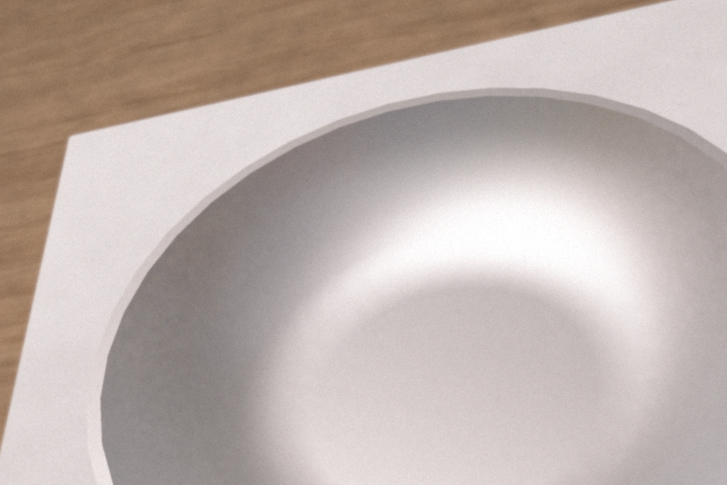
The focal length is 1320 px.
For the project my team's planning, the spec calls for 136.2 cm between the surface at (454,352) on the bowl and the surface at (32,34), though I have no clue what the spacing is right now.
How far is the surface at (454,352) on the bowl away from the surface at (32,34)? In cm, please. 209.2 centimetres
